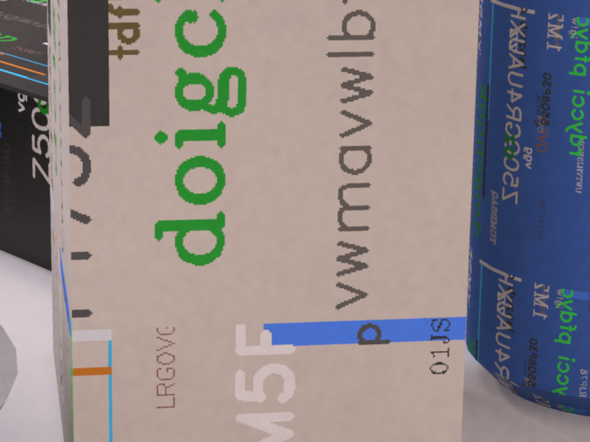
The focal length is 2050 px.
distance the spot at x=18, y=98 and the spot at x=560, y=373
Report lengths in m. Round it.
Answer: 0.16
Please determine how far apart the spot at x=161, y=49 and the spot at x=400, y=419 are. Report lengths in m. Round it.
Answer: 0.08
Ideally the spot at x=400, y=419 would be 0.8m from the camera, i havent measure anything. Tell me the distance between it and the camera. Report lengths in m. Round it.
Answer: 0.34
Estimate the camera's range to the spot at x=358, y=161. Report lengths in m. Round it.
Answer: 0.33
